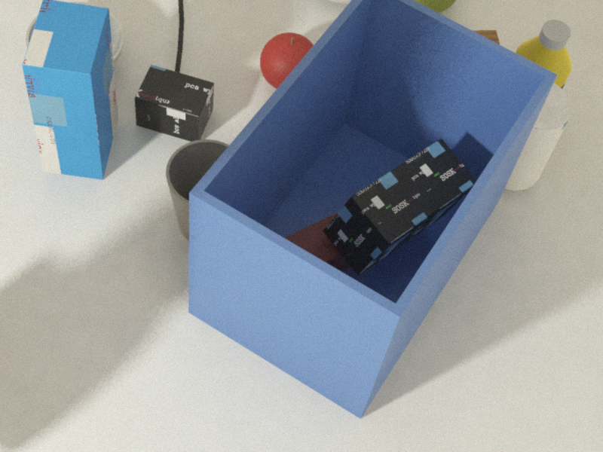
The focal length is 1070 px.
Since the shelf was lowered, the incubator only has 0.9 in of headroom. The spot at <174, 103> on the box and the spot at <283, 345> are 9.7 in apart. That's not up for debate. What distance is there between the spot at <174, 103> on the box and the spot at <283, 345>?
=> 9.7 in.
